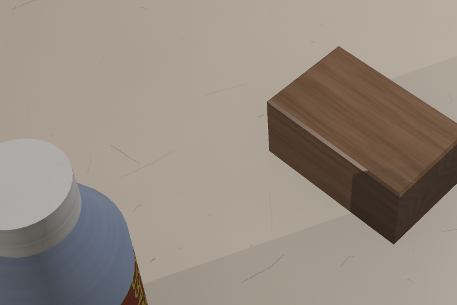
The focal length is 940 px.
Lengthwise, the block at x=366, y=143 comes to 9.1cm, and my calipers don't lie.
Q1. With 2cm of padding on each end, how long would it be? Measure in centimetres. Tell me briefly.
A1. That comes to 13.1cm.

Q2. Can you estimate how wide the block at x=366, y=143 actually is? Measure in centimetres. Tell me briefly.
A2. The block at x=366, y=143 has a width of 6.3cm.

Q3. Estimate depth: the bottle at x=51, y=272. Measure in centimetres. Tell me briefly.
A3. Measured from the camera, the bottle at x=51, y=272 is 30.7cm away.

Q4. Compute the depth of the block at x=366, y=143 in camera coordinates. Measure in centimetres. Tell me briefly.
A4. The depth of the block at x=366, y=143 is 43.1cm.

